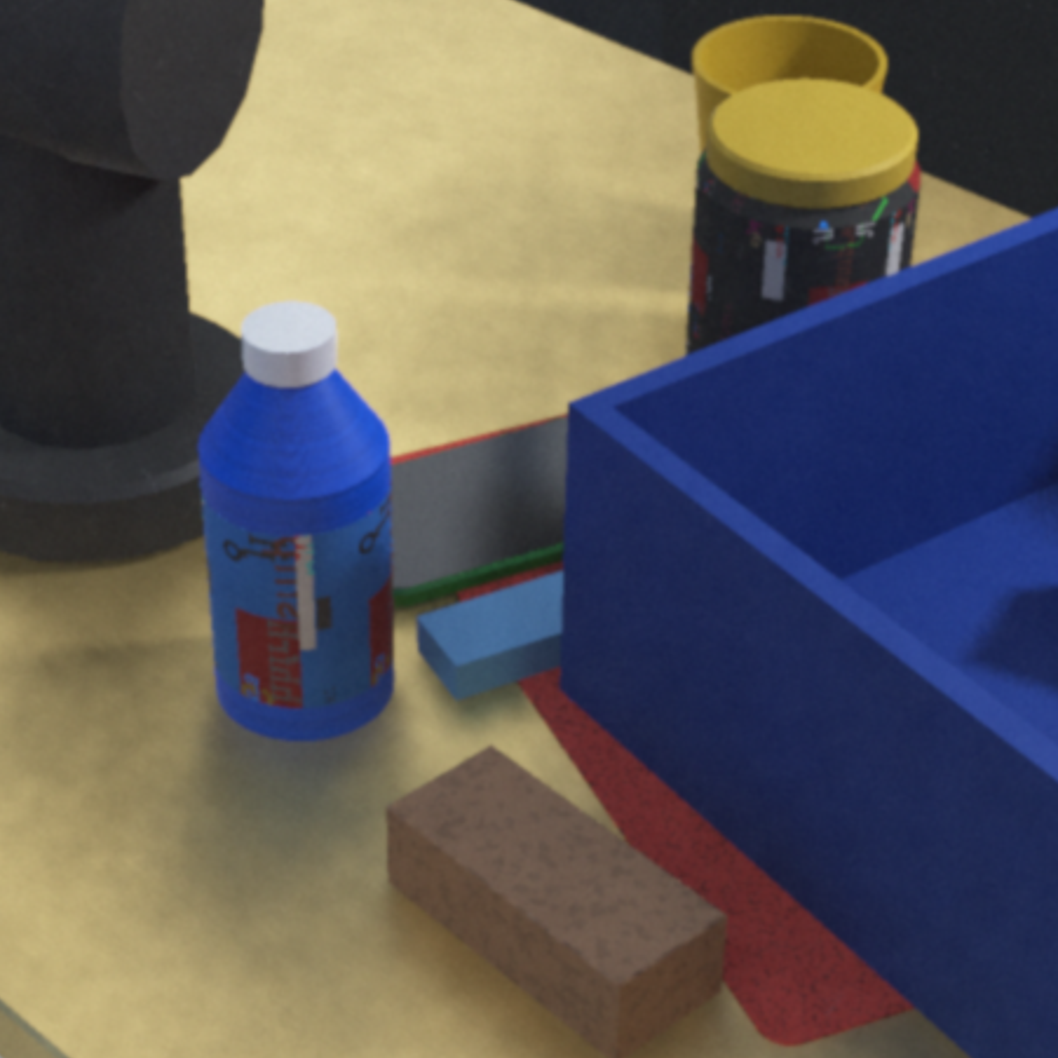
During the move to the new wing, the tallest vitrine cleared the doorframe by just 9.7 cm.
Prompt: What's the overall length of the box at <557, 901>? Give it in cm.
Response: 11 cm

